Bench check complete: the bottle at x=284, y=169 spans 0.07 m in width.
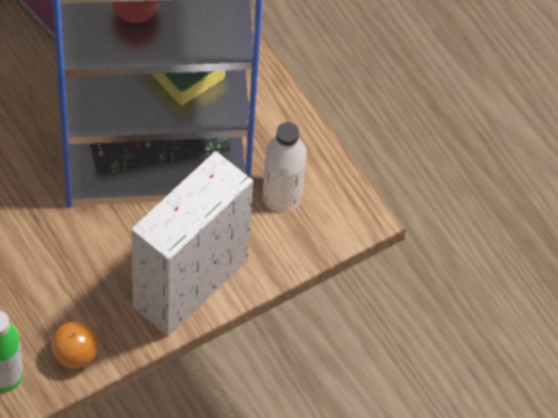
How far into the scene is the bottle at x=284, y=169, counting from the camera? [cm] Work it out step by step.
Real span = 7.0 cm (given)
Edges: (264, 165), (303, 168)
Span in the image = sqrt((303 - 264)**2 + (168 - 165)**2) = 39 px
Focal length ~ 2320 px
Distance = focal length * real span / span in the image = 2320 * 7.0 / 39 = 416.4 cm
